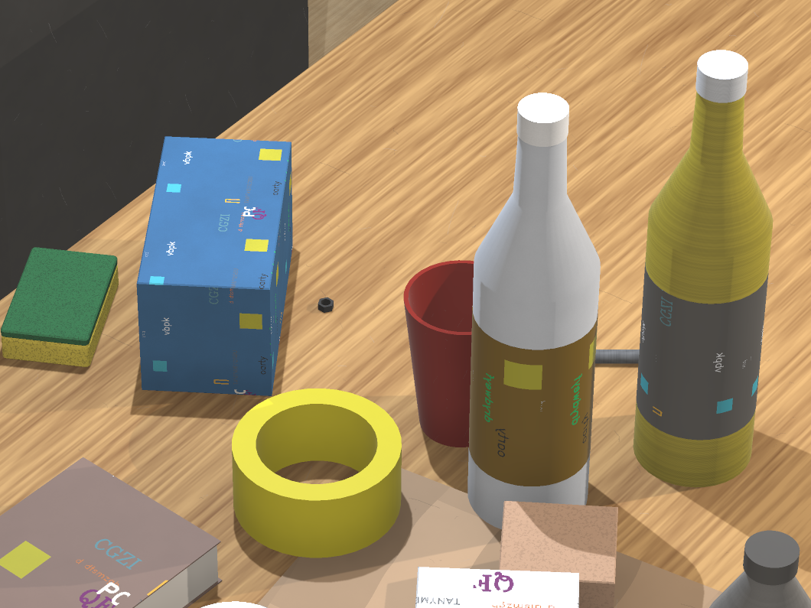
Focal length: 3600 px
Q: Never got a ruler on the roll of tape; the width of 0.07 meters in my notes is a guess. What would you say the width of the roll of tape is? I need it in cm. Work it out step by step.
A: Distance: about 222.9 cm
Endpoints: (232, 473), (401, 473)
Span in the image = 401 - 232 = 169 px
Physical span = distance * span in the image / focal length = 222.9 * 169 / 3600 = 10.5 cm
